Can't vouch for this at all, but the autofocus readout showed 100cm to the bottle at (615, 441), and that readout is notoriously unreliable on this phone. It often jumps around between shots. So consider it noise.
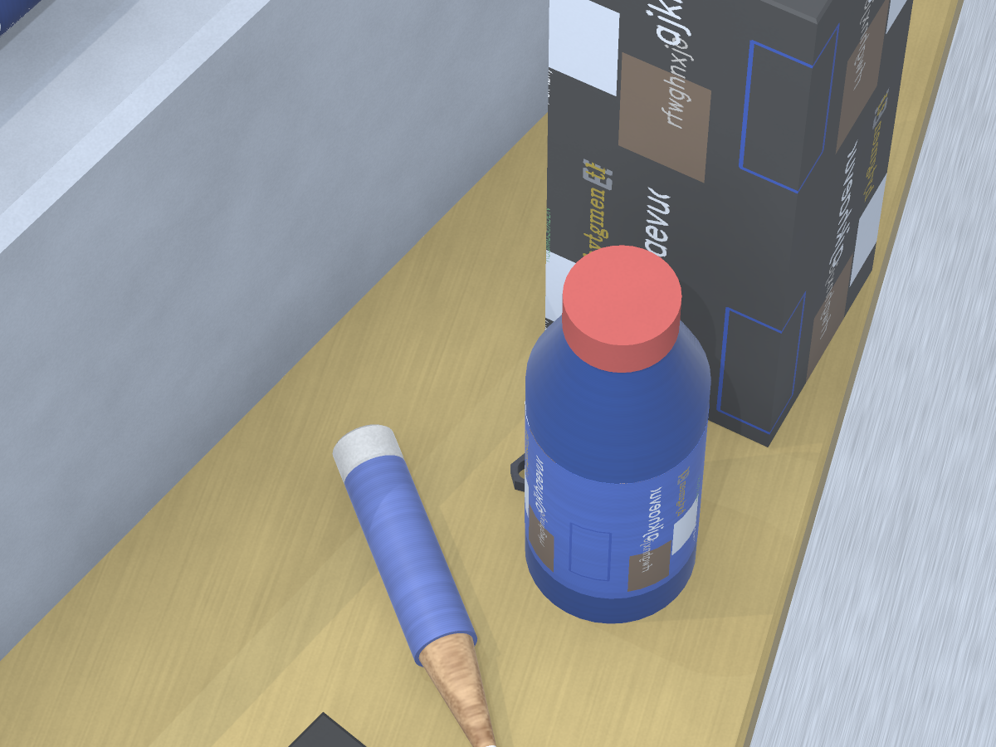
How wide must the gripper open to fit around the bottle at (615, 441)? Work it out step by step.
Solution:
Distance from the camera ≈ 95.7 cm
Endpoints: (524, 433), (705, 436)
Span in pixels = √((705 - 524)² + (436 - 433)²) = 181 px
Focal length ≈ 3640 px
Real span = distance from the camera · span in pixels / focal length = 95.7 · 181 / 3640 = 4.8 cm
